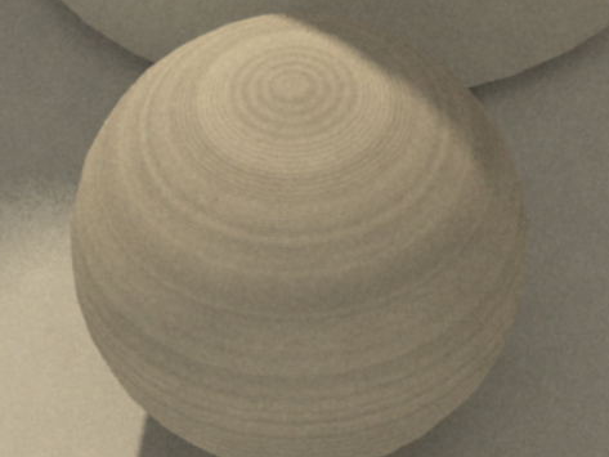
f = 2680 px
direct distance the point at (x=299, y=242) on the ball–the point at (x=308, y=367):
2 cm
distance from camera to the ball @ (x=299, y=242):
36 cm
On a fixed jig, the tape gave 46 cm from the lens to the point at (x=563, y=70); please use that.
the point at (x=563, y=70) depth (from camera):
46 cm
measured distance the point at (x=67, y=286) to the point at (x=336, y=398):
8 cm
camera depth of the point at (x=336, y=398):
37 cm
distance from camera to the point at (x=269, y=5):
44 cm
